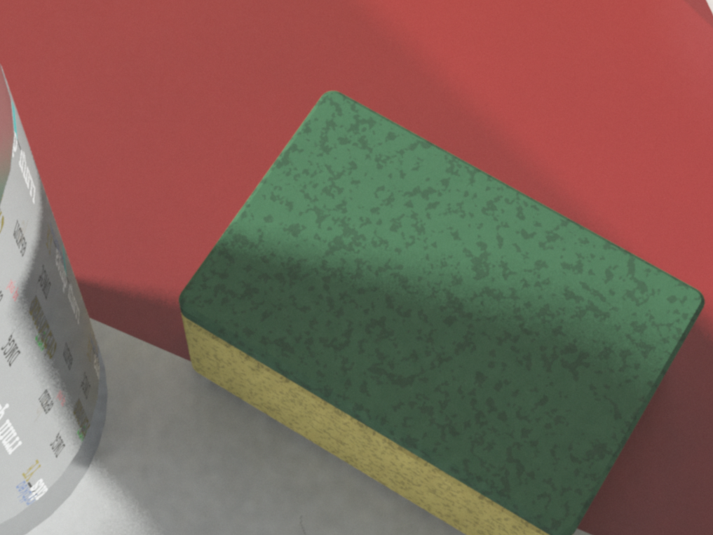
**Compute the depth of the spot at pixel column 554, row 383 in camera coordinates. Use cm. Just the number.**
31.8

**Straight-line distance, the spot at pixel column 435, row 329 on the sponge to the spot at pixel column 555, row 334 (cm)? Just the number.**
2.4

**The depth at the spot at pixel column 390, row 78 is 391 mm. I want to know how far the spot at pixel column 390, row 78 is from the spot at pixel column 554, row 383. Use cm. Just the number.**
10.4

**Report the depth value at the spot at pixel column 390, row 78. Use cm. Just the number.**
39.1

